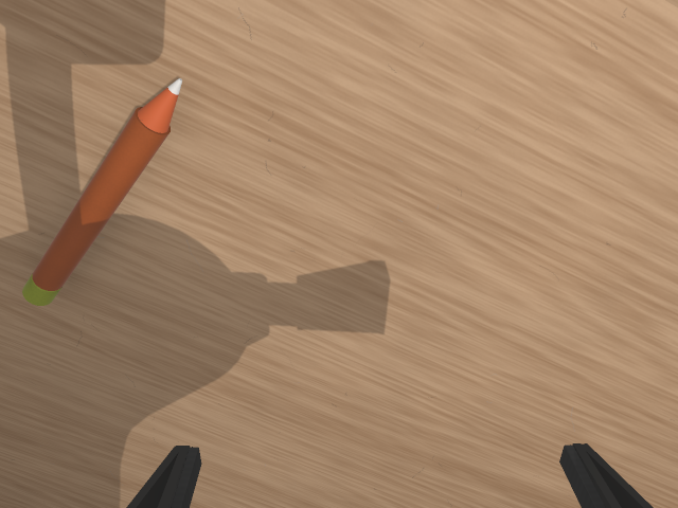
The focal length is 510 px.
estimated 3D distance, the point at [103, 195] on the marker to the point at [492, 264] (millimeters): 163
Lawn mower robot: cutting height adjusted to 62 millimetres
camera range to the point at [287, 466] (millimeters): 317
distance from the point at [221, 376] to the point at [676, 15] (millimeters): 250
